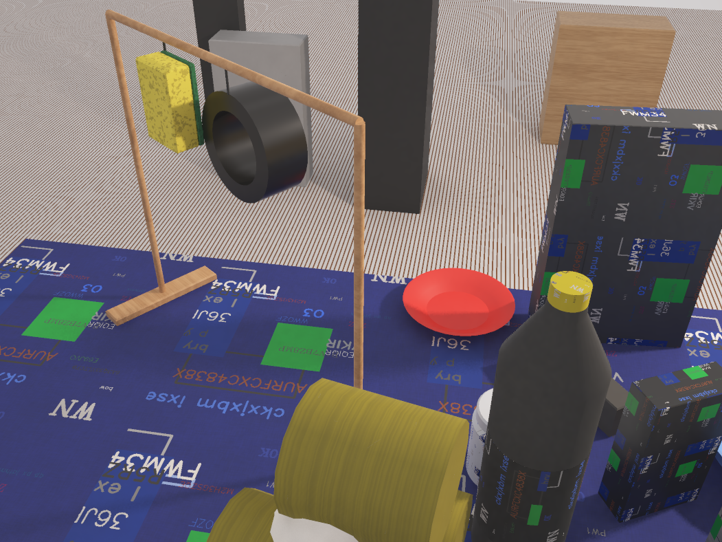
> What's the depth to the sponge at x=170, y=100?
69.7 centimetres
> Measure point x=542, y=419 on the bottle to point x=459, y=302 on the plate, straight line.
46.5 centimetres
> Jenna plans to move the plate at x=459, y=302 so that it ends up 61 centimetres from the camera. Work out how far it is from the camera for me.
100.4 centimetres
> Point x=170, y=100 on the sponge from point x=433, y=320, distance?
45.9 centimetres
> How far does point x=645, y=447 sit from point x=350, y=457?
37.3 centimetres
